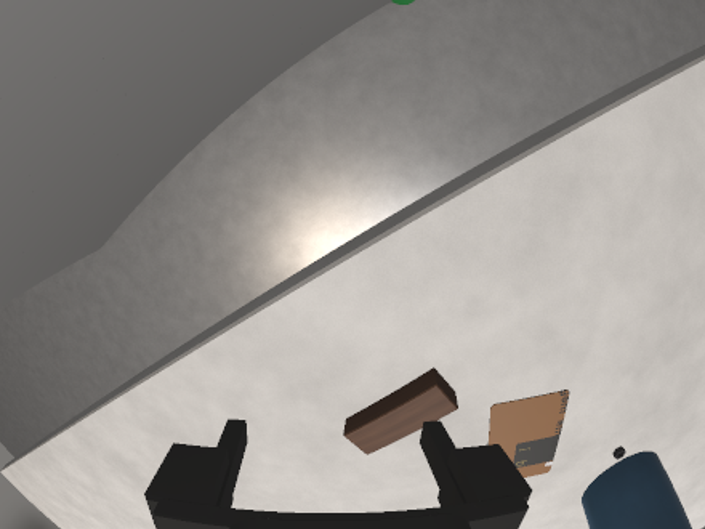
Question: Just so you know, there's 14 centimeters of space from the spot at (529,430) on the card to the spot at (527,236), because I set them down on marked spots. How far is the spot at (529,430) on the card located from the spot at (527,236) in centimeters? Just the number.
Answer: 14

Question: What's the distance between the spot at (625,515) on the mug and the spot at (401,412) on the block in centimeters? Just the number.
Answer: 22.6

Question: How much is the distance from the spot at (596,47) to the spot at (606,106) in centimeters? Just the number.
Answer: 108.5

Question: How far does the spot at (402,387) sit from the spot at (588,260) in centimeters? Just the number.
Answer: 13.3

